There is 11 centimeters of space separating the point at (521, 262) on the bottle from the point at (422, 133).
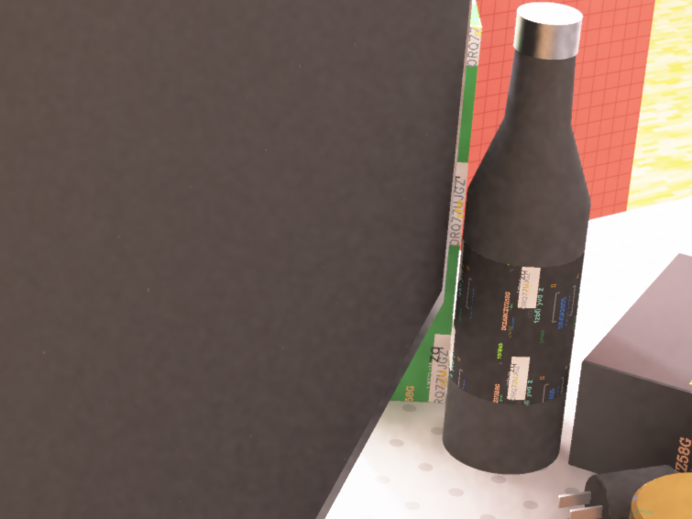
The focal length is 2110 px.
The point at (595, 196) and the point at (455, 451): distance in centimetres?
69.3 centimeters
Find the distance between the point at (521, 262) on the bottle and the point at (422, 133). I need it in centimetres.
11 centimeters
